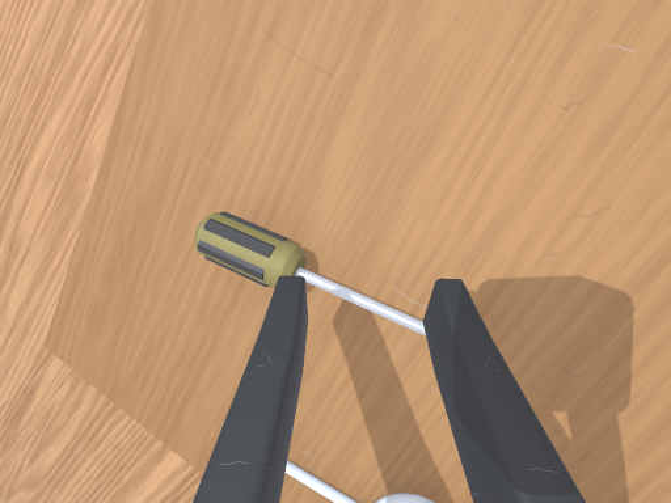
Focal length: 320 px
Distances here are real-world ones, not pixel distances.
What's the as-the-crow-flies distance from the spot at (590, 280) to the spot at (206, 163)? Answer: 0.16 m
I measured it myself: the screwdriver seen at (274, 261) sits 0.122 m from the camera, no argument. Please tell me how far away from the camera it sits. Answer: 0.122 m
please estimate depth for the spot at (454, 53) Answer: 0.114 m
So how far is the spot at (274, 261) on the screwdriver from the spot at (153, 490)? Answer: 0.171 m
